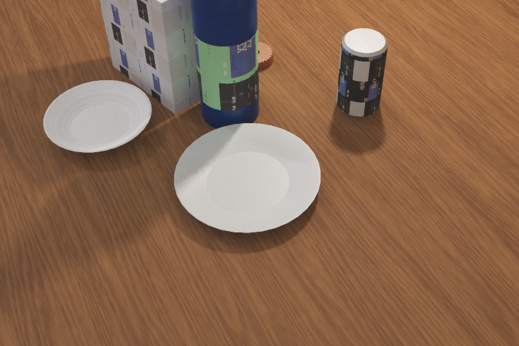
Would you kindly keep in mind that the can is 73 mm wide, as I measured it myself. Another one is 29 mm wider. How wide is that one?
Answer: 102 mm.
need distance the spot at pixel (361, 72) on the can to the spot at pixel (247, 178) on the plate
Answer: About 252 mm.
